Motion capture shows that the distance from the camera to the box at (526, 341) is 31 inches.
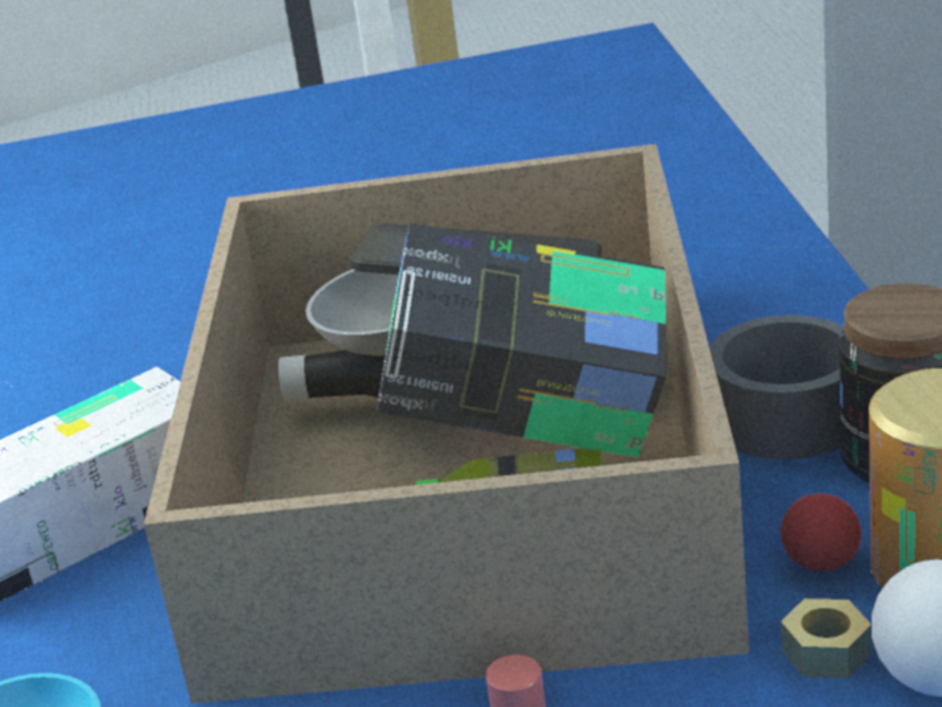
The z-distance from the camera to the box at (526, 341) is 31 inches.
